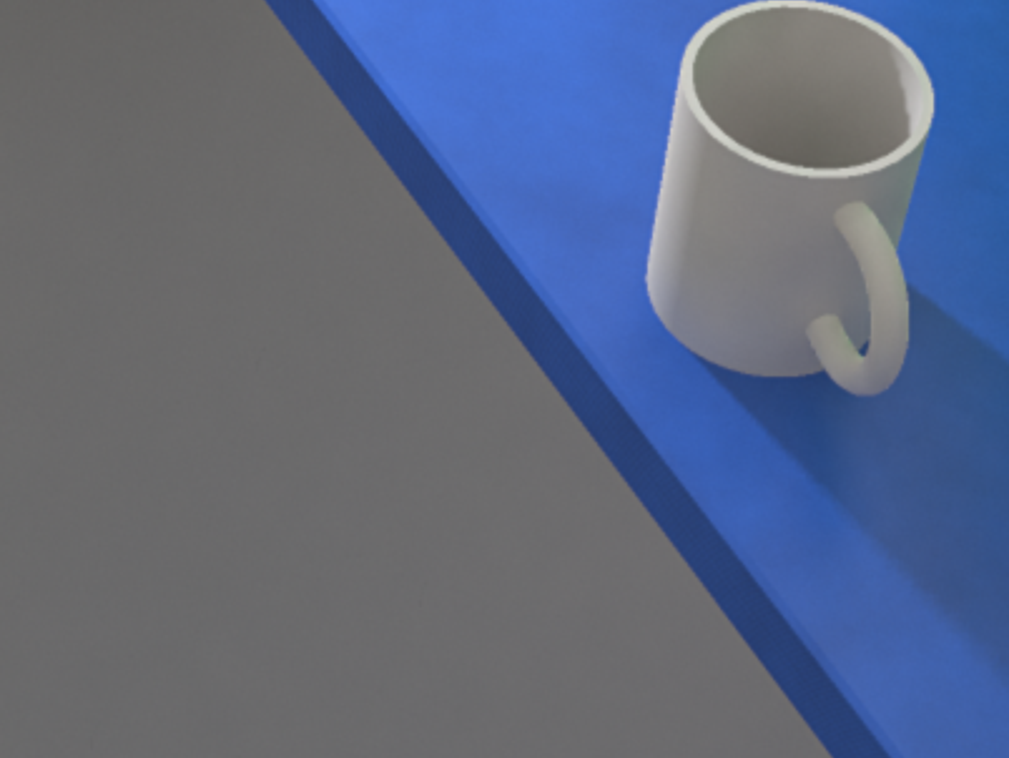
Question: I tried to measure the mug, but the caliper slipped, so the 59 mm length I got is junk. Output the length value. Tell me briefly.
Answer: 103 mm, roughly.

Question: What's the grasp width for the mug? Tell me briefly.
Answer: 66 mm or so.

